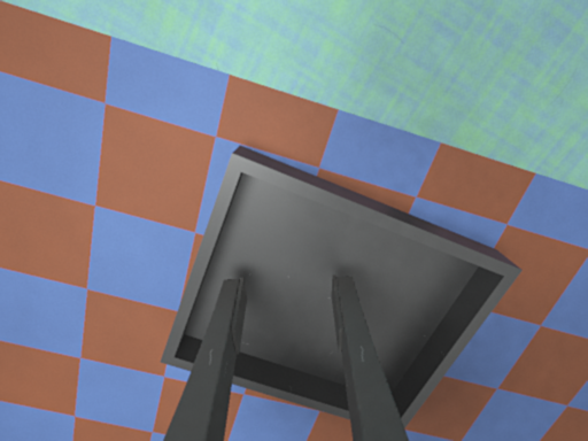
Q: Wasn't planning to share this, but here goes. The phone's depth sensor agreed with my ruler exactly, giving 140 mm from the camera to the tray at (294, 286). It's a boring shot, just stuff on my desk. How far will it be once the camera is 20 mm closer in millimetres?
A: 120 mm
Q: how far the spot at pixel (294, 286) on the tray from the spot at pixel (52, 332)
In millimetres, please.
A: ~111 mm
